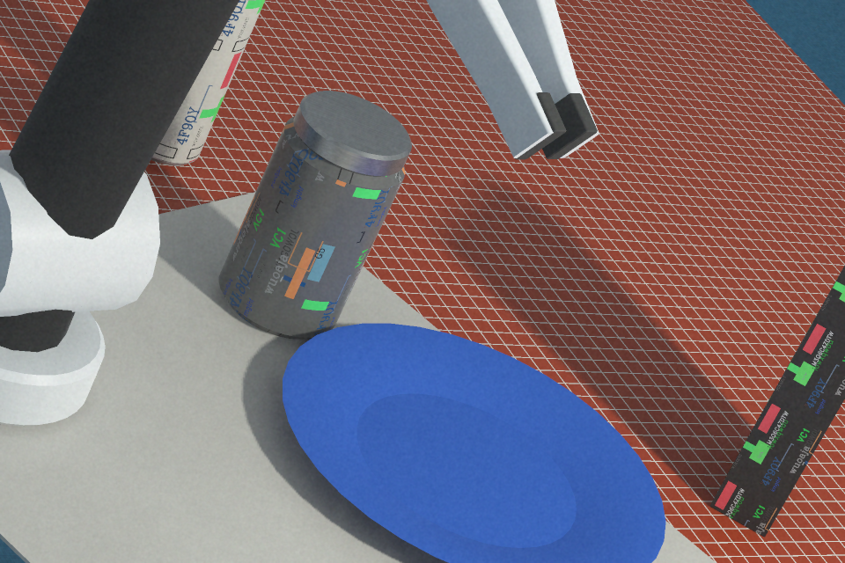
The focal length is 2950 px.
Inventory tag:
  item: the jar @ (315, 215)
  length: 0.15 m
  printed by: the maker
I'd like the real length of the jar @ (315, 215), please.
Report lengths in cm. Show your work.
Real size = 15.0 cm (from the question)
So the length is 15.0 cm.
